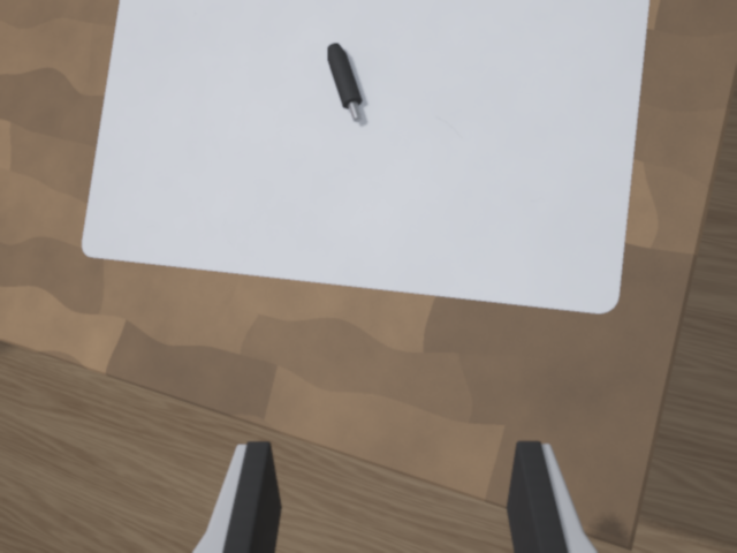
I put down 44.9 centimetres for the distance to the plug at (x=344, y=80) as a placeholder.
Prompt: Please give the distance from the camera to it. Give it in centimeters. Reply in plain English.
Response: 36.2 cm, roughly.

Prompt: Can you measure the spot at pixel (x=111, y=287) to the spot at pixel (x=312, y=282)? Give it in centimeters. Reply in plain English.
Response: It's about 14.1 cm.

